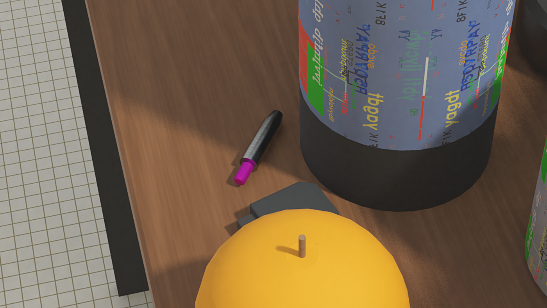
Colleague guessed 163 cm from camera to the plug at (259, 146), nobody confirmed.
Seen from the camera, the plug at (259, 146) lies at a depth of 55.7 cm.
